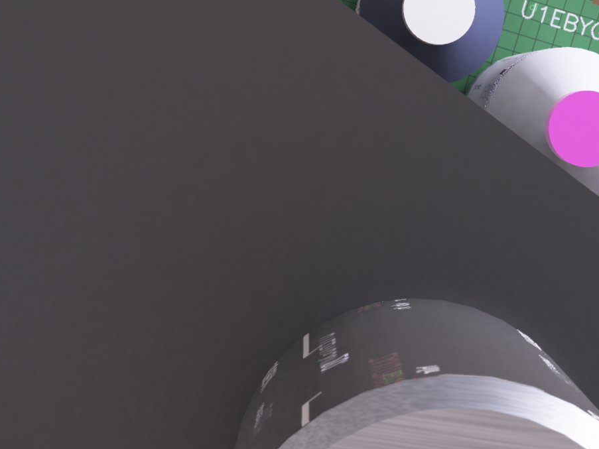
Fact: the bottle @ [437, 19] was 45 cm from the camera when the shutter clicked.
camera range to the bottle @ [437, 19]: 45 cm
